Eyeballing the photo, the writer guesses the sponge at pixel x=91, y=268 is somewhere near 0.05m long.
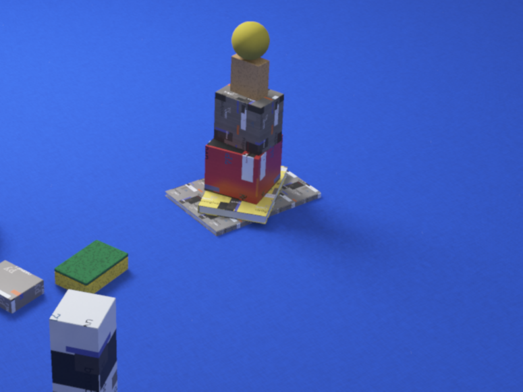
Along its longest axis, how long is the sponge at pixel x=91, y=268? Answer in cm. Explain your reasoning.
Distance from the camera ≈ 203.8 cm
Edge pixels: (64, 287), (119, 249)
Size in pixels = √((119 − 64)² + (287 − 249)²) = 67 px
Focal length ≈ 1220 px
Physical size = distance from the camera × size in pixels ÷ focal length = 203.8 × 67 ÷ 1220 = 11.2 cm
